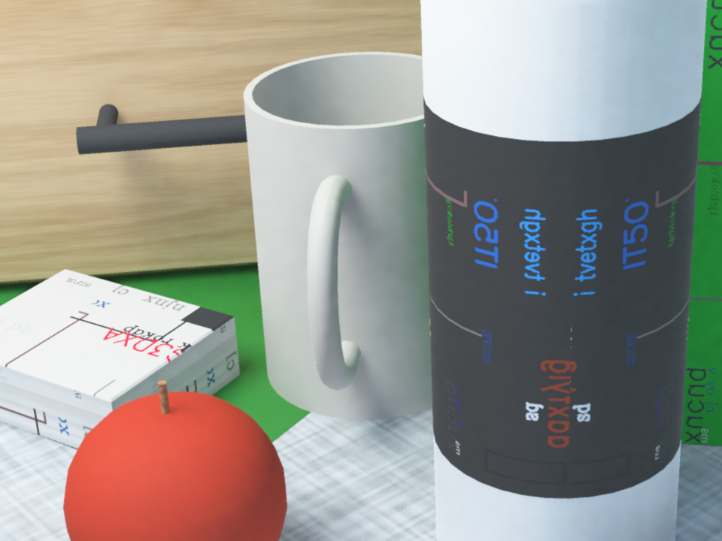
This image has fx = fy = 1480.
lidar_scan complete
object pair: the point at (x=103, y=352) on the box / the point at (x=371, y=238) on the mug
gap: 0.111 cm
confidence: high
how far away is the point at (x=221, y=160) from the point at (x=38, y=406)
I get 0.145 metres.
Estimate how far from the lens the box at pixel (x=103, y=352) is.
Somewhere near 0.542 metres.
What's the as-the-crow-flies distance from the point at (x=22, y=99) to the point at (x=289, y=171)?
0.157 metres or so.
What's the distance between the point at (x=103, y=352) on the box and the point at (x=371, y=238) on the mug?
It looks closer to 0.111 metres, so I'd double-check that 0.111 cm.
